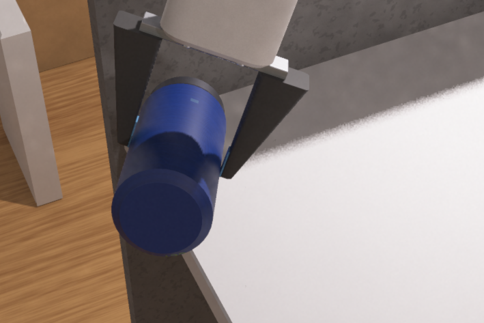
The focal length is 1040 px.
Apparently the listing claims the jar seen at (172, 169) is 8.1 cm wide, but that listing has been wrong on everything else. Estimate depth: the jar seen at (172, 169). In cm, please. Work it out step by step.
Actual size ≈ 5.9 cm
Edge pixels: (125, 159), (219, 173)
Size in pixels = √((219 − 125)² + (173 − 159)²) = 95 px
Distance = focal length × actual size ÷ size in pixels = 1040 × 5.9 ÷ 95 = 64.6 cm
